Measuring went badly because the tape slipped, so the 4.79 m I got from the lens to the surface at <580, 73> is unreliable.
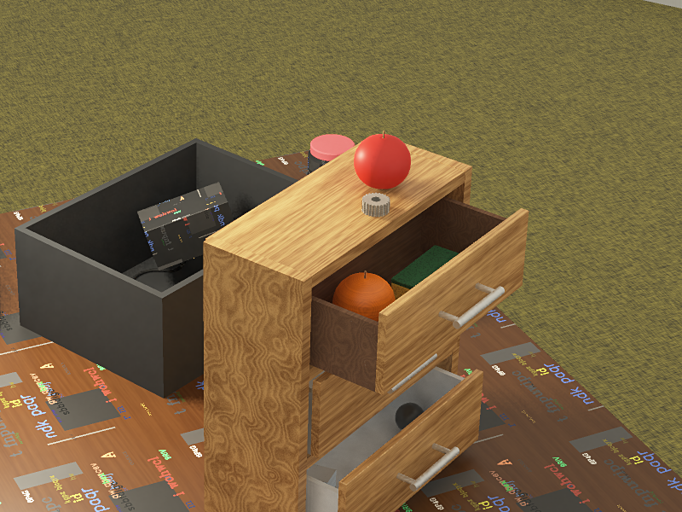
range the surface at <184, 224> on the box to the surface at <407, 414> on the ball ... 0.53 m
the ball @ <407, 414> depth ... 2.8 m
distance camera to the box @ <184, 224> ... 3.12 m
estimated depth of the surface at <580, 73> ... 5.94 m
